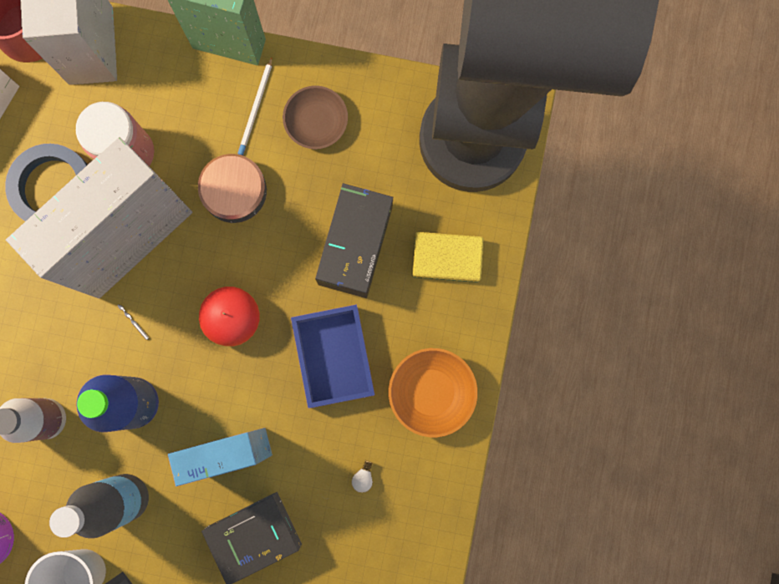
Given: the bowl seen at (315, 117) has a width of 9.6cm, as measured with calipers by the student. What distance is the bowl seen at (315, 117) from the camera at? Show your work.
Physical size = 9.6 cm, as given
Opposite edges: (282, 116), (347, 116)
Size in pixels = 347 - 282 = 65 px
Focal length ≈ 930 px
Depth = focal length × physical size / size in pixels = 930 × 9.6 / 65 = 137.4 cm
